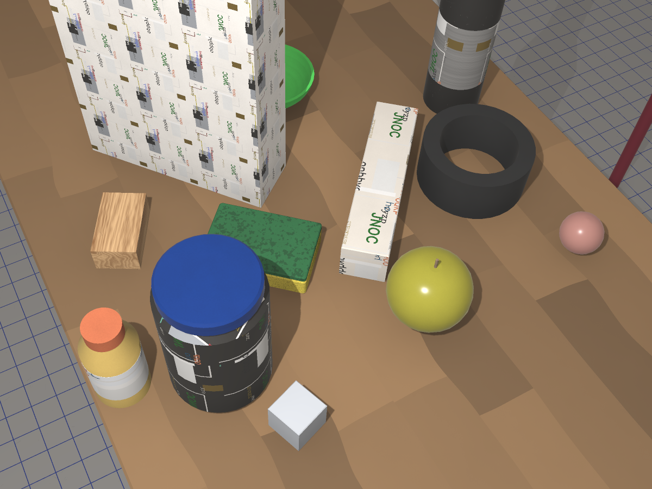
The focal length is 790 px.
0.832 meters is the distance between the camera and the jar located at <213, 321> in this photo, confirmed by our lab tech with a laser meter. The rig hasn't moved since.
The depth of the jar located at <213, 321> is 0.832 meters.
